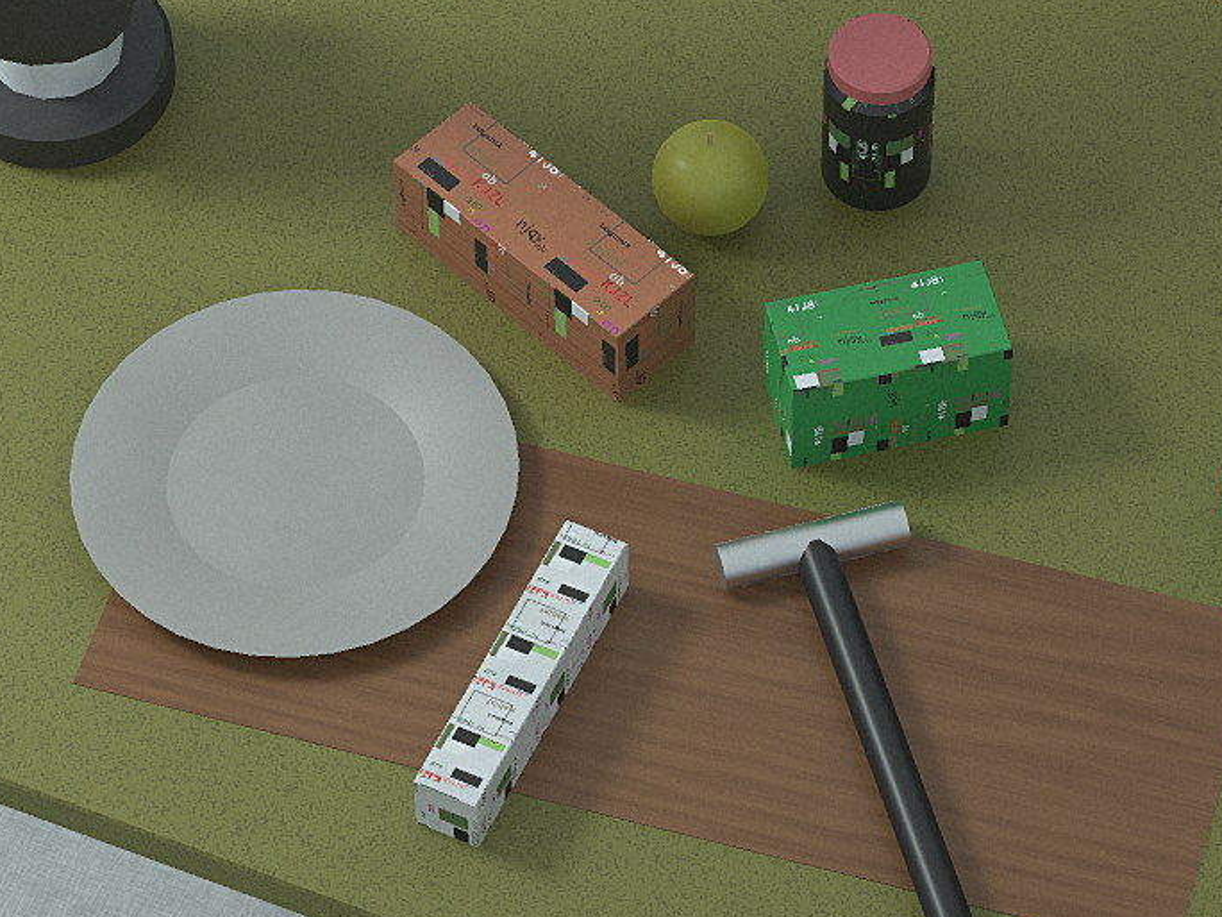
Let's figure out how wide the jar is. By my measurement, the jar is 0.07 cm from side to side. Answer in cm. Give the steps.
0.07 cm can't be right, so I'll go by the picture.
Depth ≈ 347.5 cm
Endpoints: (822, 109), (933, 114)
Apparent size = √((933 − 822)² + (114 − 109)²) = 111 px
Focal length ≈ 5910 px
True size = depth × apparent size ÷ focal length = 347.5 × 111 ÷ 5910 = 6.5 cm
